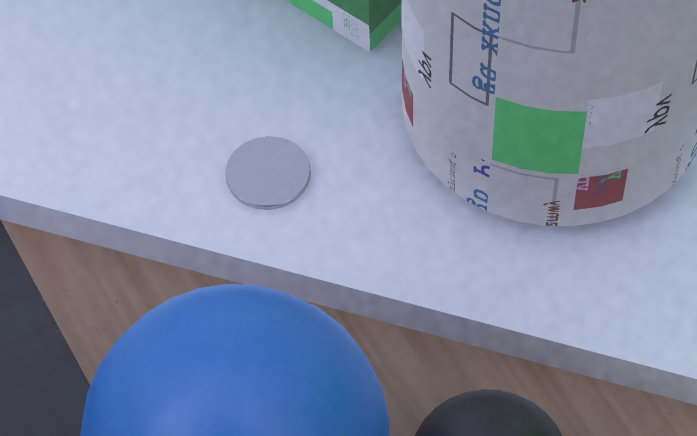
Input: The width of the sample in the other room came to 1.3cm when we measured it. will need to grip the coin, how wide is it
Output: 2.3cm.
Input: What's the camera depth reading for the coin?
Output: 49.4cm.
